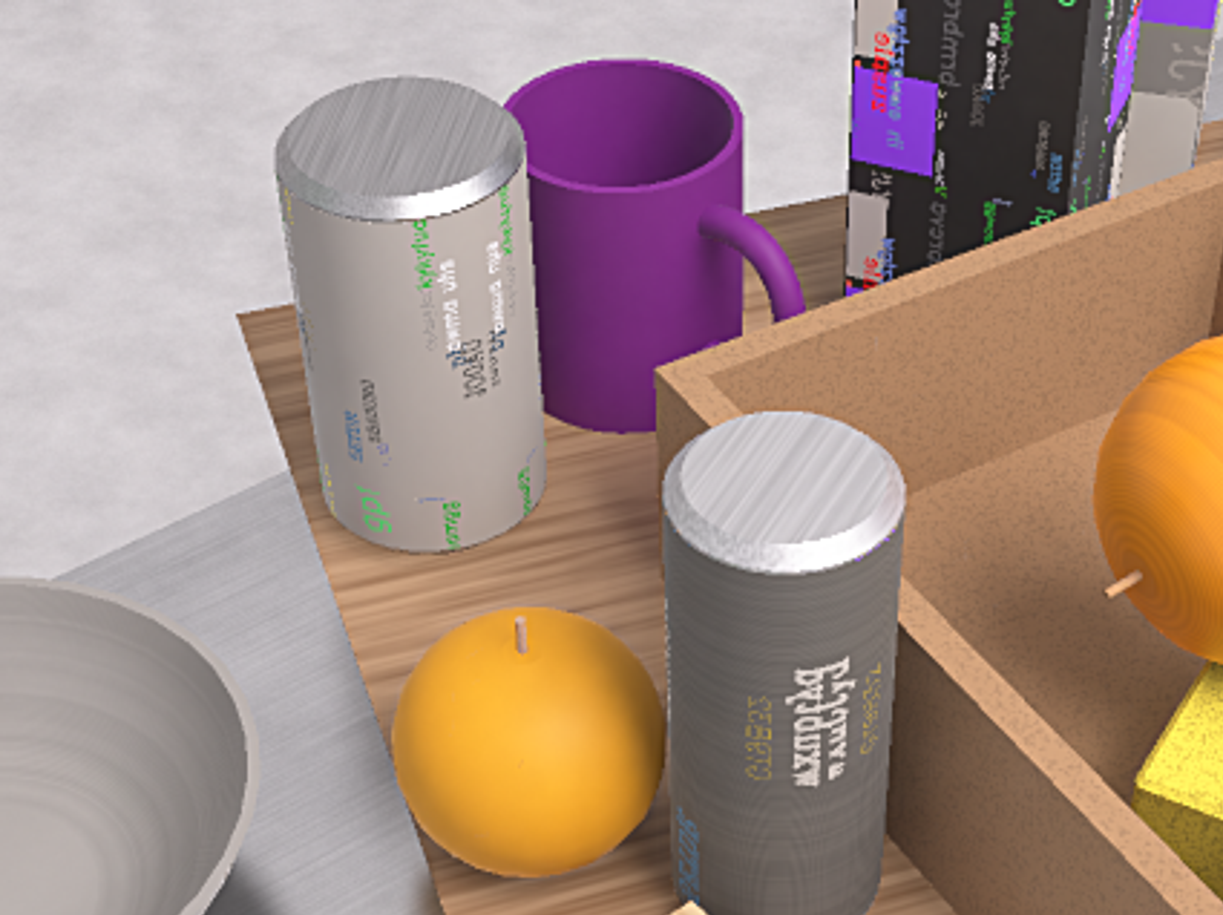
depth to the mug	72.1 centimetres
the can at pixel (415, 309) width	6.3 centimetres
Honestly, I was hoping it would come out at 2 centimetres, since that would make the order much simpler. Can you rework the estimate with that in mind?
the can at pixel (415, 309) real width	6.3 centimetres
